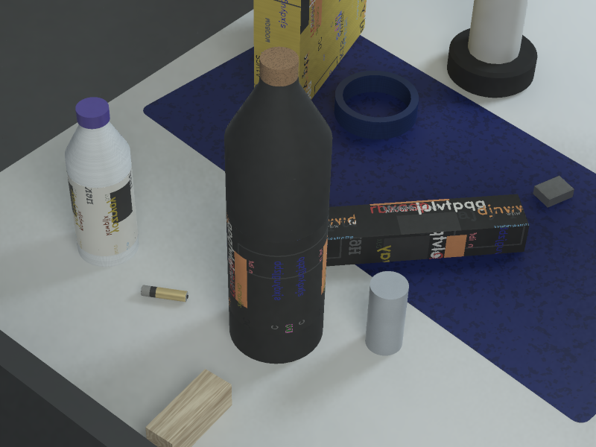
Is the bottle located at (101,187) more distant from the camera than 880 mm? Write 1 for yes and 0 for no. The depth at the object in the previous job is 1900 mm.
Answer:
1
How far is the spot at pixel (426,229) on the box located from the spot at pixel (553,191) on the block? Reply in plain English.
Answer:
Straight-line distance, the spot at pixel (426,229) on the box to the spot at pixel (553,191) on the block: 167 mm.
